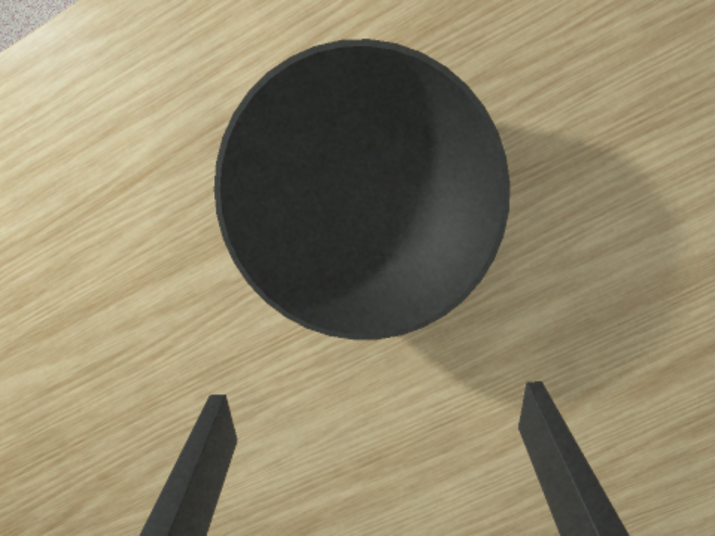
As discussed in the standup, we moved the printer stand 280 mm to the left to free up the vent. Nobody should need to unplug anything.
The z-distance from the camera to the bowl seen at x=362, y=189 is 250 mm.
